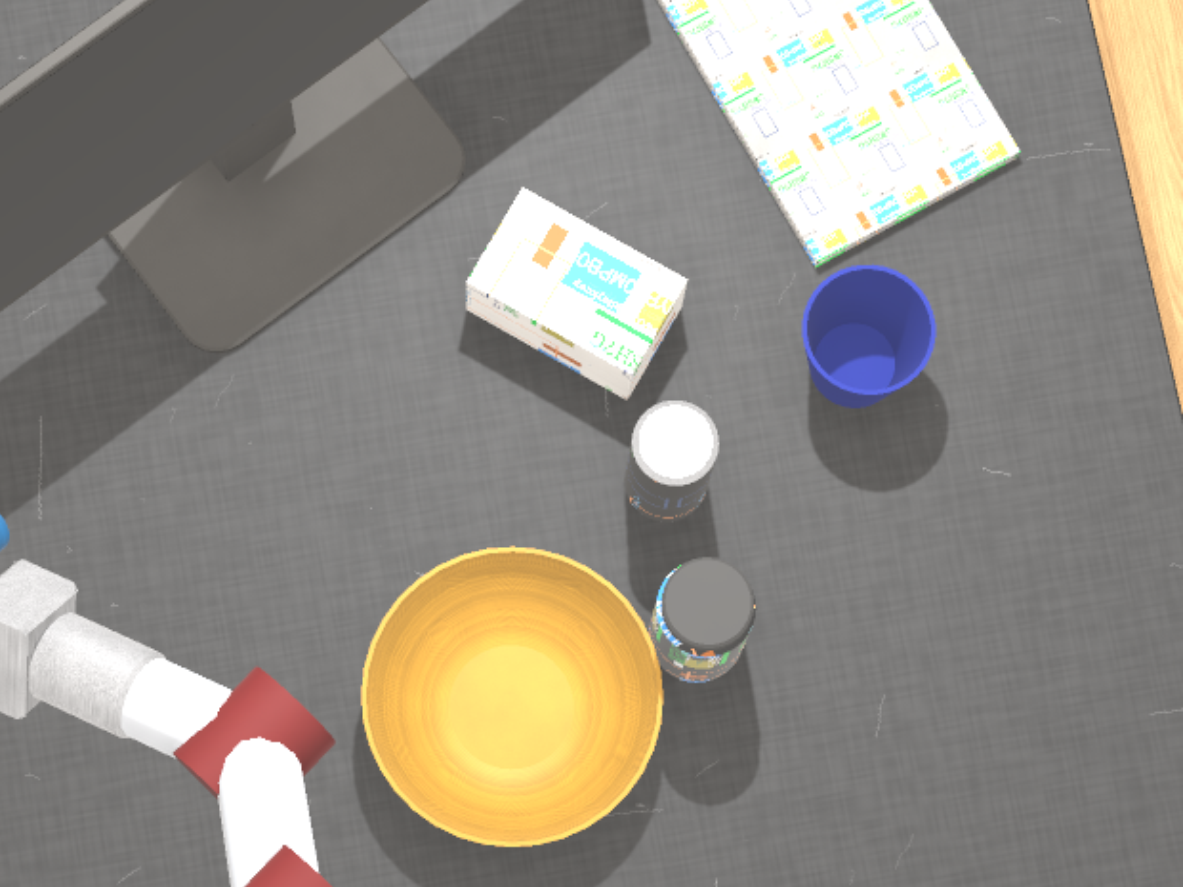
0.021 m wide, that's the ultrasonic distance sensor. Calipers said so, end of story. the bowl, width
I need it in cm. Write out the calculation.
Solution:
Depth ≈ 256.2 cm
Opposite edges: (377, 630), (645, 763)
Size in the image = √((645 - 377)² + (763 - 630)²) = 299 px
Focal length ≈ 4130 px
Actual size = depth × size in the image / focal length = 256.2 × 299 / 4130 = 18.5 cm
